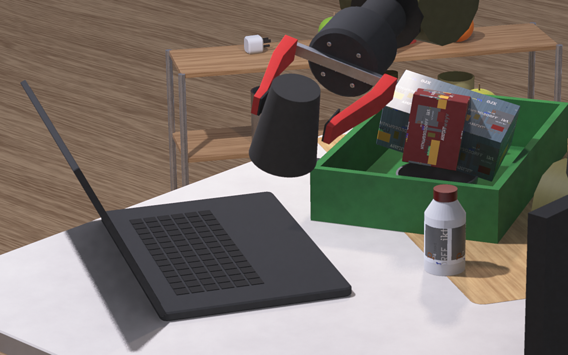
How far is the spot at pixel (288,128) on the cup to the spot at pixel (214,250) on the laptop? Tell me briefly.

They're about 62cm apart.

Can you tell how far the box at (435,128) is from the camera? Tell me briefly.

Depth: 266cm.

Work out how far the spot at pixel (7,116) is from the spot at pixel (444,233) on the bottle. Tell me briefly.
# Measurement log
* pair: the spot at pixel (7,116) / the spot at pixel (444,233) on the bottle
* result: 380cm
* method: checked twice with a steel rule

I get 380cm.

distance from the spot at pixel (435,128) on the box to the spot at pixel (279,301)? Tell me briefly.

I get 38cm.

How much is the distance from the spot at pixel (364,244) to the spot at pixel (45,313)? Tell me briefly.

I get 45cm.

